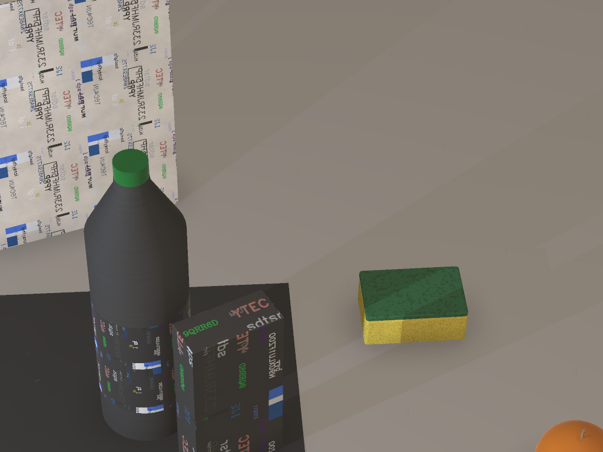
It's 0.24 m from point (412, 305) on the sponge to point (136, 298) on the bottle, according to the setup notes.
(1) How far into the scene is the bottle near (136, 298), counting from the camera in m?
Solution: 1.05 m
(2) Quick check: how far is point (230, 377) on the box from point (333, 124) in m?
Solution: 0.38 m
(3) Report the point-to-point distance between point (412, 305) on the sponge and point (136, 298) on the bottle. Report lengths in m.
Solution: 0.24 m
